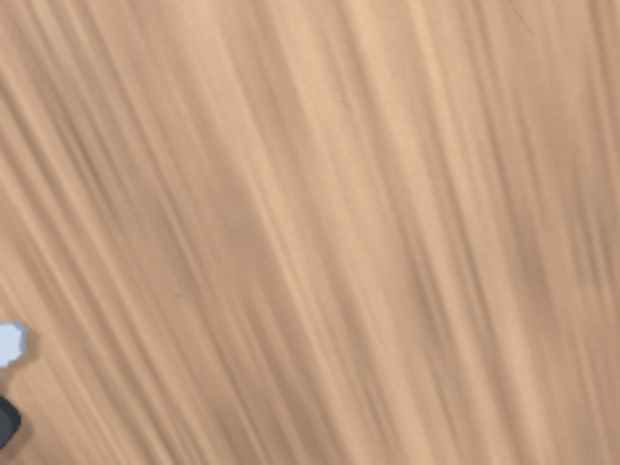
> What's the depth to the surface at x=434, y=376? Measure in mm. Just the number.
126
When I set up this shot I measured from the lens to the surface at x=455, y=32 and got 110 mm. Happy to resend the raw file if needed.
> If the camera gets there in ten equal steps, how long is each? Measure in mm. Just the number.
11
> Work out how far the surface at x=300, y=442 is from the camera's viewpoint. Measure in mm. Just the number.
141
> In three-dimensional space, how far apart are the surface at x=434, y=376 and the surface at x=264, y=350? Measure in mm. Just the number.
35
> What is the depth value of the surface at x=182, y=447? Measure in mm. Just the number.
150
